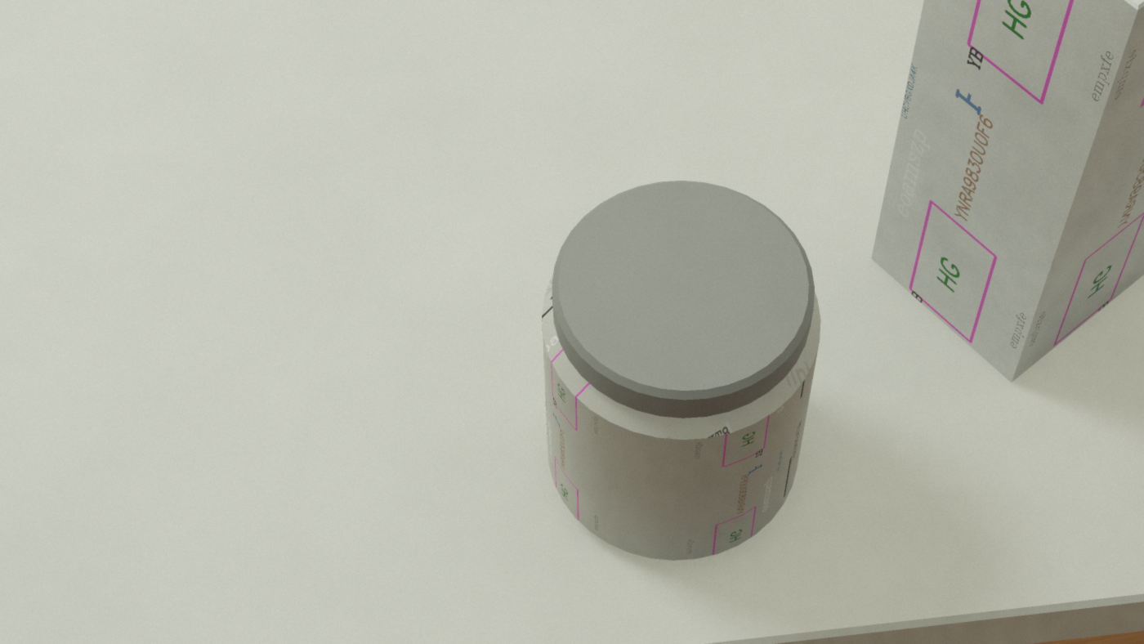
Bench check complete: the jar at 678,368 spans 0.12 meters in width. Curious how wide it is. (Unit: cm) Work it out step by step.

Physical span = 12.0 cm (from the question)
Answer: 12.0 cm
